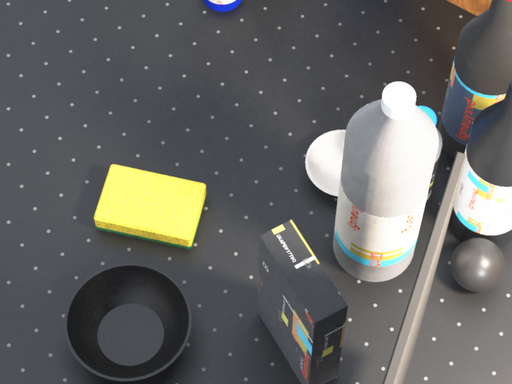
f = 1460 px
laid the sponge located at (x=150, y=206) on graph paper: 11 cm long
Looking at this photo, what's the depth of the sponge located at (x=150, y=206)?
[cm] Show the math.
True size = 11.0 cm, as given
Edge pixels: (100, 195), (200, 217)
Size in the image = sqrt((200 - 100)^2 + (217 - 195)^2) = 102 px
Distance from the camera = focal length * true size / size in the image = 1460 * 11.0 / 102 = 157.5 cm
